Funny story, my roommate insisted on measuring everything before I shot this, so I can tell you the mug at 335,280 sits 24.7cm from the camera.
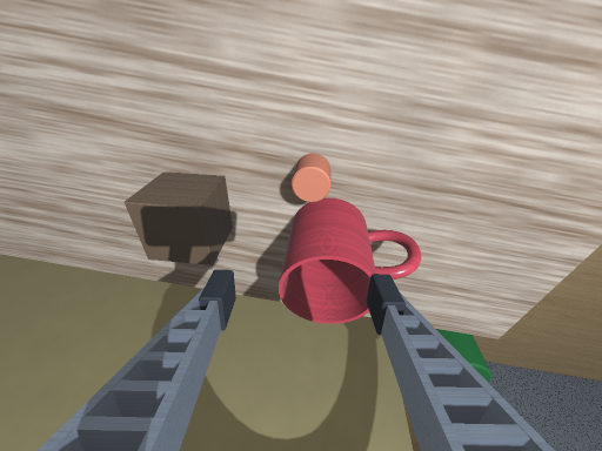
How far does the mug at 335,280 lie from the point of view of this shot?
24.7cm
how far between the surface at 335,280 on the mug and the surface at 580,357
224.6cm
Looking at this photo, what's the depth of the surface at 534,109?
18.1cm
